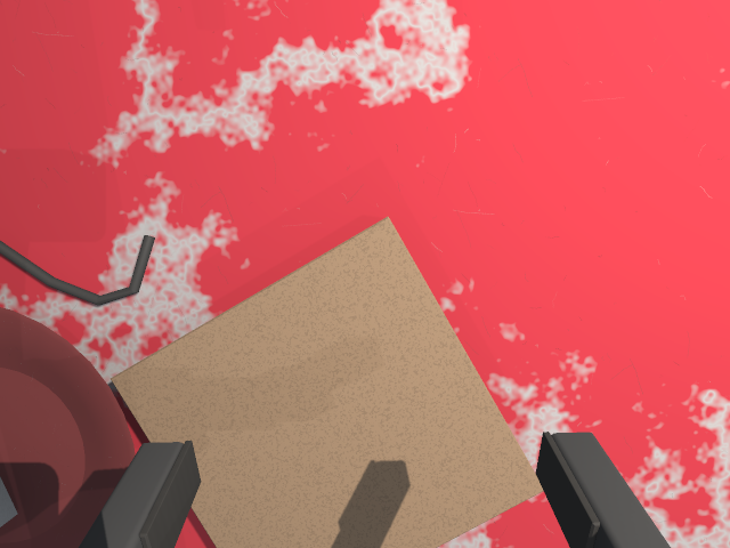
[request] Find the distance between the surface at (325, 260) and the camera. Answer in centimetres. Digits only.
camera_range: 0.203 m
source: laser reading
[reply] 20.3
